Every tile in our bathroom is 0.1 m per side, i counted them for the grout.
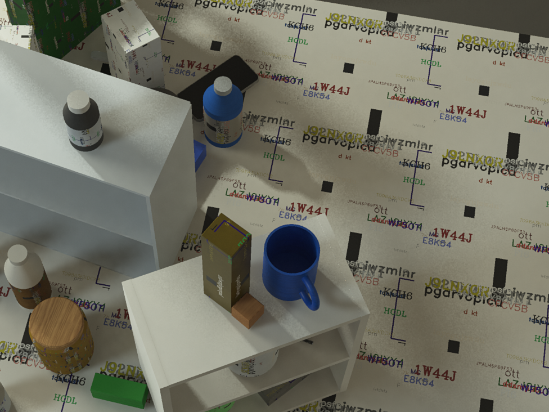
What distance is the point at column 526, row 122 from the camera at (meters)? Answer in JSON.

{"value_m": 2.06}

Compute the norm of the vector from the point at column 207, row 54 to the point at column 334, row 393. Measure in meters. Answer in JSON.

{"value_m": 0.67}

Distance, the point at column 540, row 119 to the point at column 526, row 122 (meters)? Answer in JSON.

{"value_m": 0.03}

